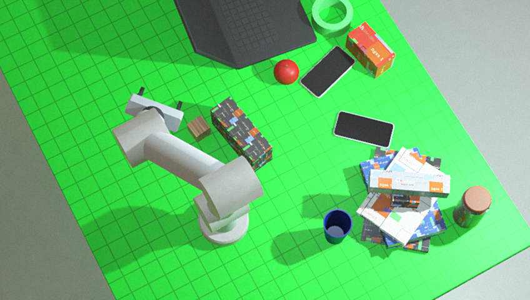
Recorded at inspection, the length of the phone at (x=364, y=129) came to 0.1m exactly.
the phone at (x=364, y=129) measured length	0.1m
